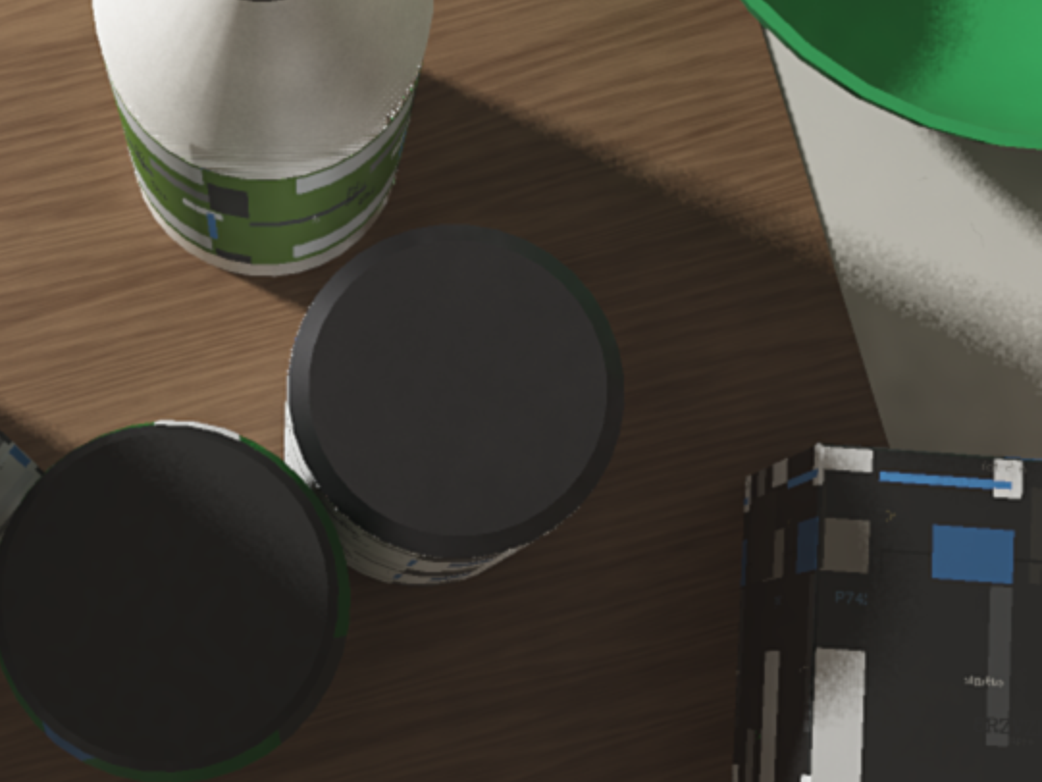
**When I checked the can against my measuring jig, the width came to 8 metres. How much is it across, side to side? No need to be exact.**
I think there's been a mix-up: it looks like 0.07 metres, not 8 metres.

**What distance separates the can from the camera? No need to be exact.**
Depth: 0.43 metres.

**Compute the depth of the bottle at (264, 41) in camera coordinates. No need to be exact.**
About 0.41 metres from the camera.

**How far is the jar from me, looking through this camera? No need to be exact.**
The camera is 0.41 metres from the jar.

